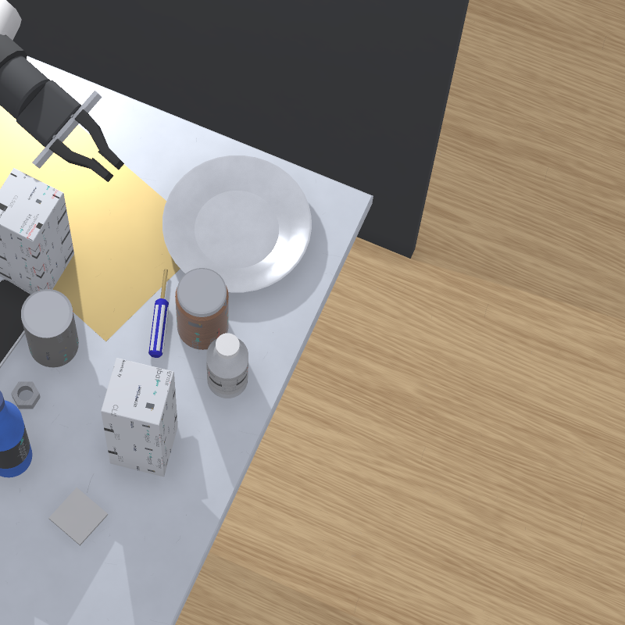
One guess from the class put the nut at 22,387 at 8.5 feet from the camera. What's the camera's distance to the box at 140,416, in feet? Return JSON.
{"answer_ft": 8.3}

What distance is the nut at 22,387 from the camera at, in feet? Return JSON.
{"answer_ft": 9}

